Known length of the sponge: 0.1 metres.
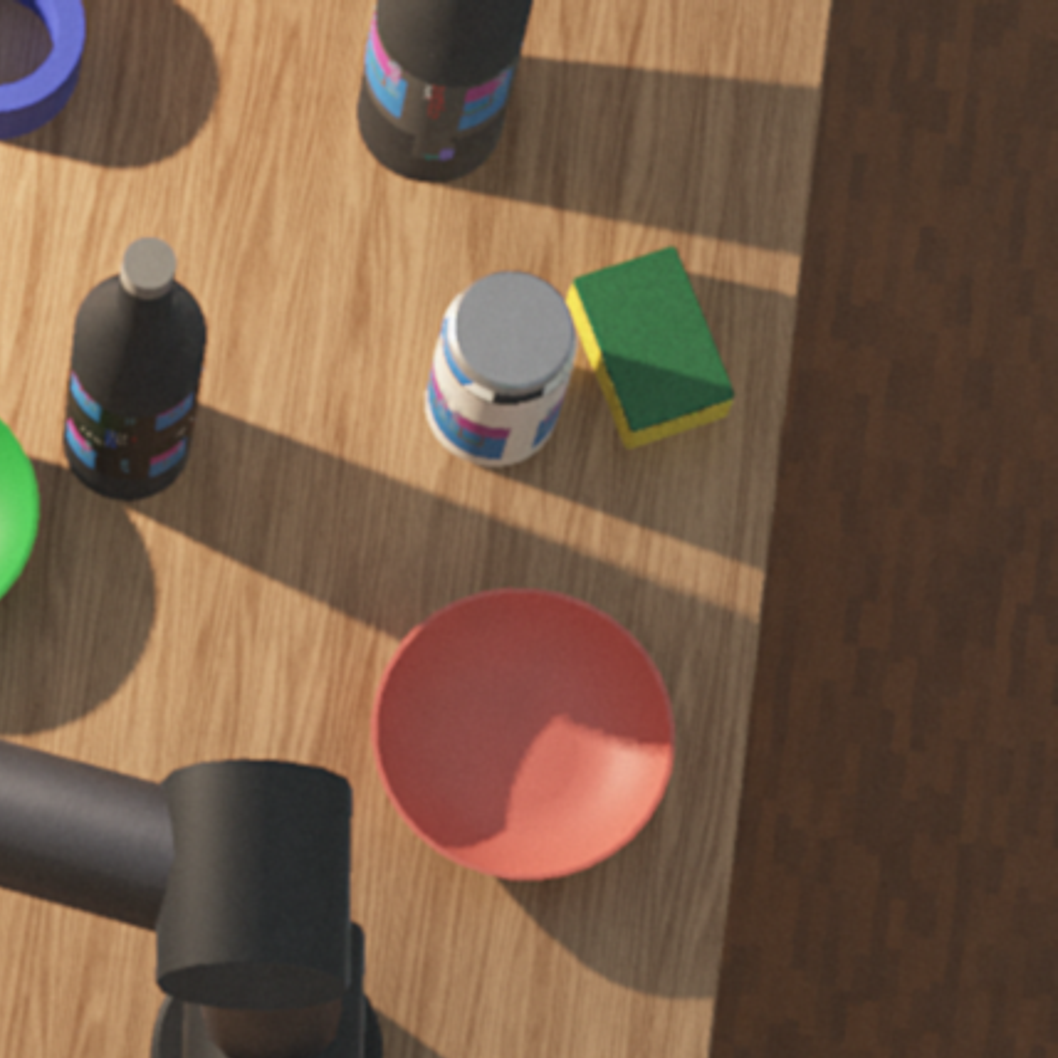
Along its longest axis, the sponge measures 0.1 metres.
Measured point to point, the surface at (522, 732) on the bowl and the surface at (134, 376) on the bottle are 0.3 metres apart.
